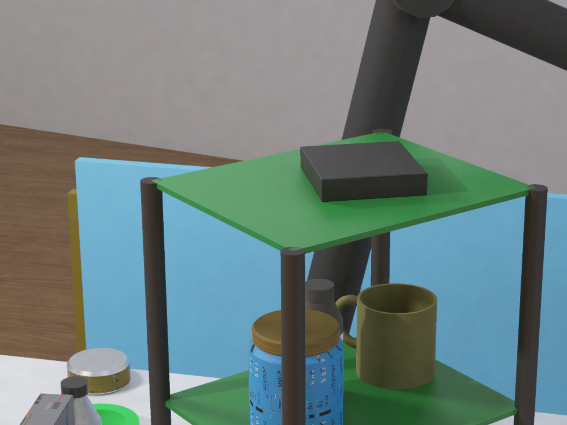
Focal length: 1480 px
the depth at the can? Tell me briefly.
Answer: It's 1.97m away.
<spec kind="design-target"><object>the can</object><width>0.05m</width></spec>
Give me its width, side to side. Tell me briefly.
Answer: Somewhere near 0.08m.
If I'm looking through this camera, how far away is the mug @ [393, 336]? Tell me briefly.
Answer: It's about 1.46m away.
